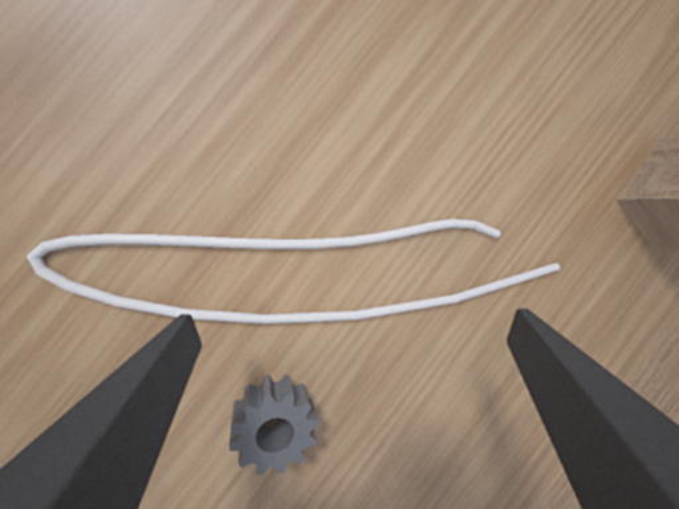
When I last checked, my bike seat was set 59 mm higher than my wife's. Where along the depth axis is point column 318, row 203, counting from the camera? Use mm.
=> 153 mm
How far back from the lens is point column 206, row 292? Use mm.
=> 147 mm
